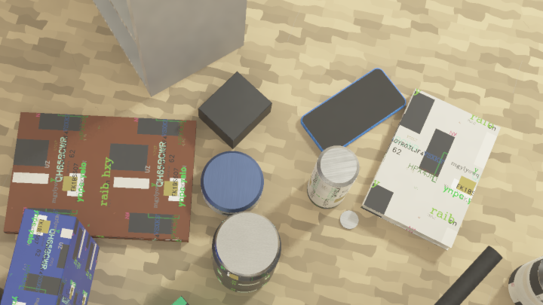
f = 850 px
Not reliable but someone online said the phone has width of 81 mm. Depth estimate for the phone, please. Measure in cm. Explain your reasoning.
Real size ≈ 7.0 cm
Opposite edges: (340, 91), (367, 132)
Size in the image = √((367 - 340)² + (132 - 91)²) = 49 px
Distance from the camera = focal length × real size / size in the image = 850 × 7.0 / 49 = 121.4 cm
